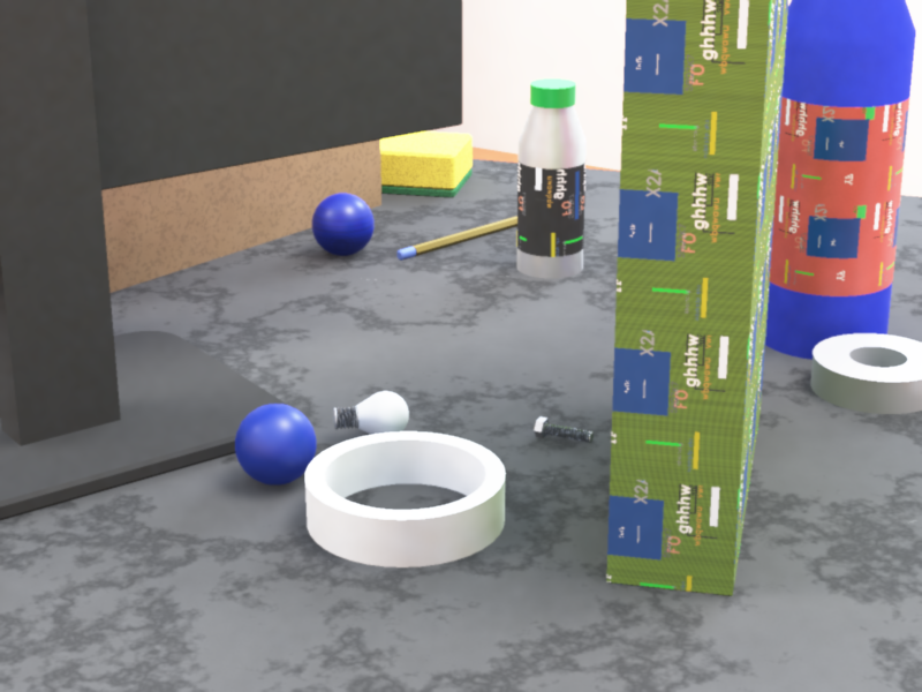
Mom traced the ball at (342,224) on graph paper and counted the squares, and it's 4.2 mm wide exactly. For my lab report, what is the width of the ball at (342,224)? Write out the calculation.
4.2 mm can't be right, so I'll go by the picture.
Depth ≈ 114.9 cm
Opposite edges: (320, 202), (364, 246)
Span in the image = √((364 - 320)² + (246 - 202)²) = 62 px
Focal length ≈ 1700 px
True span = depth · span in the image / focal length = 114.9 · 62 / 1700 = 4.2 cm
